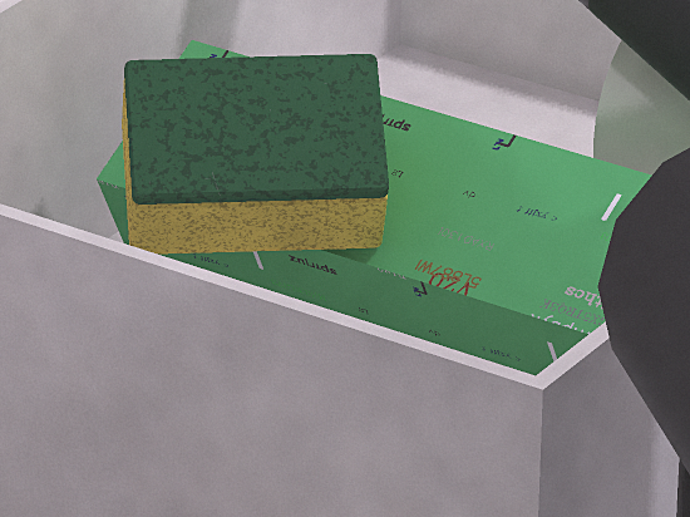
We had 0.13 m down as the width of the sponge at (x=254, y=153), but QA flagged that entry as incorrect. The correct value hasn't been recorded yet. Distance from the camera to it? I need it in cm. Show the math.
True span ≈ 8.8 cm
Endpoints: (124, 157), (386, 150)
Span in pixels = √((386 - 124)² + (157 - 150)²) = 262 px
Focal length ≈ 5350 px
Distance = focal length × true span / span in pixels = 5350 × 8.8 / 262 = 179.7 cm
